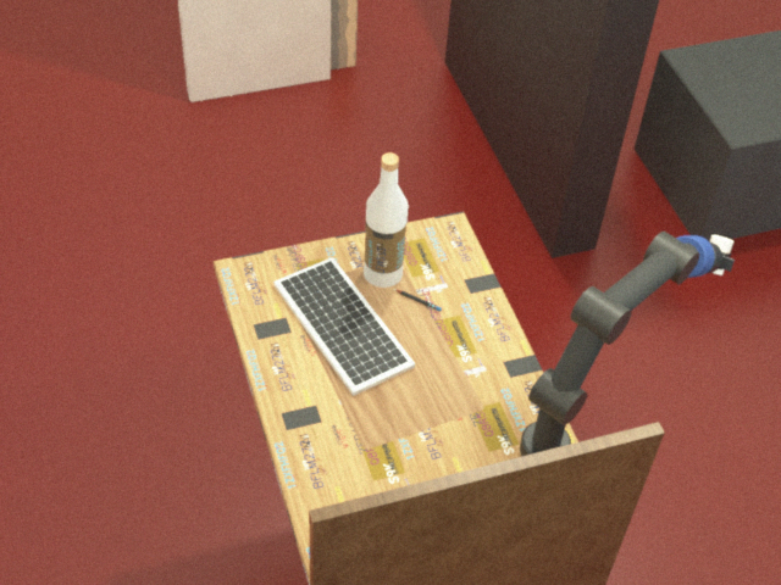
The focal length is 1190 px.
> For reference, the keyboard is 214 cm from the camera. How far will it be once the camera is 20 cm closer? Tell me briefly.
That would be 194 cm.
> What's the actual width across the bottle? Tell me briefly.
7 cm
